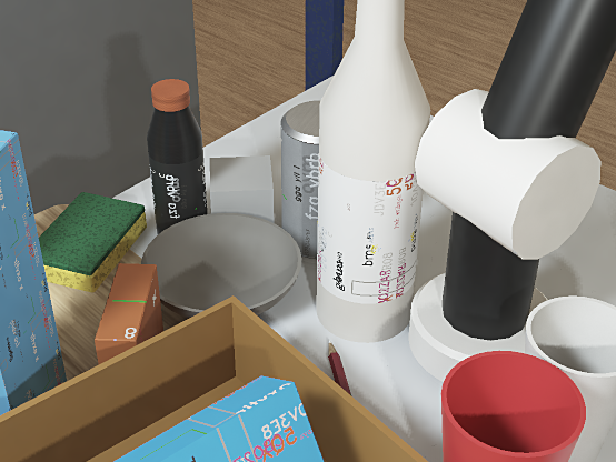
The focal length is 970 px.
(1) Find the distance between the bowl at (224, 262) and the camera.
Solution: Roughly 814 millimeters.
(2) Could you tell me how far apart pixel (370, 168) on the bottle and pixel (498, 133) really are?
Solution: Roughly 88 millimeters.
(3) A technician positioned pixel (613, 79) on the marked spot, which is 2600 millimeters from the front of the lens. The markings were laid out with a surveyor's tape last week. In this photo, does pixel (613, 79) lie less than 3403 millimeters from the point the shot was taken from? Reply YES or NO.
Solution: YES.
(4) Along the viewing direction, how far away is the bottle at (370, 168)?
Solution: Roughly 590 millimeters.
